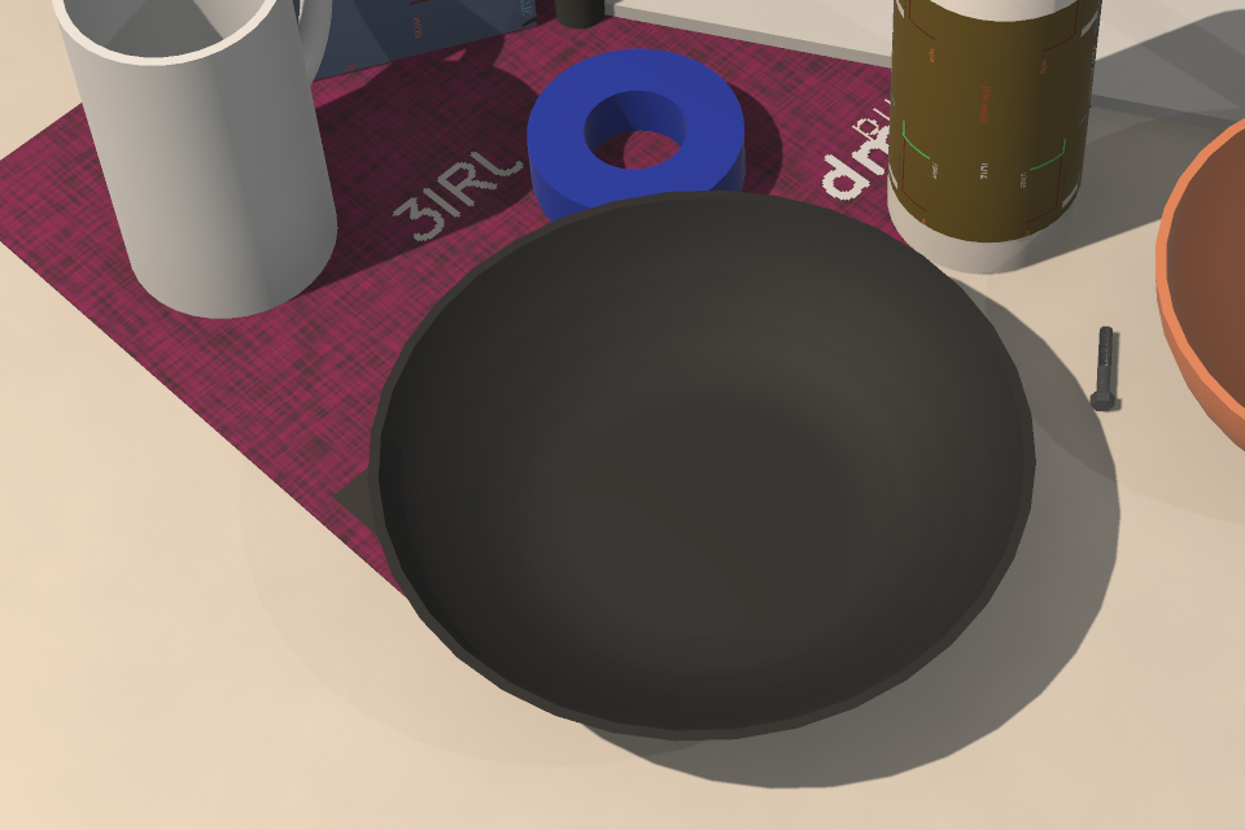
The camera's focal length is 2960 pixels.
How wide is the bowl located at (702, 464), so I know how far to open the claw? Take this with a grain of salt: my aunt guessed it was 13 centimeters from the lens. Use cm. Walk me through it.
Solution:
Distance from the camera ≈ 81.5 cm
Edges: (368, 465), (1035, 465)
Size in pixels = 1035 - 368 = 667 px
Actual size = distance from the camera · size in pixels / focal length = 81.5 · 667 / 2960 = 18.4 cm
